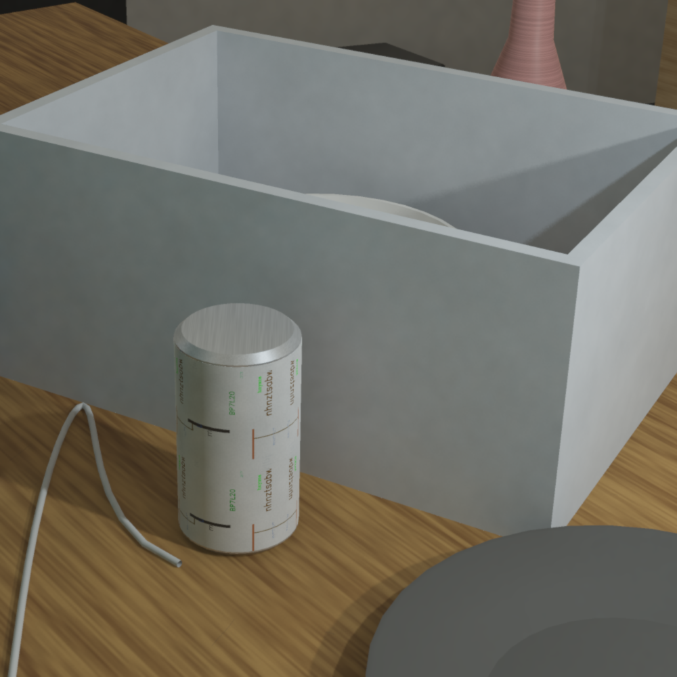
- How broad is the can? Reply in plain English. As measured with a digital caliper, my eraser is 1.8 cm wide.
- Something like 6.5 cm.
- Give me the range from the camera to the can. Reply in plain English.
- 76 cm from the camera.
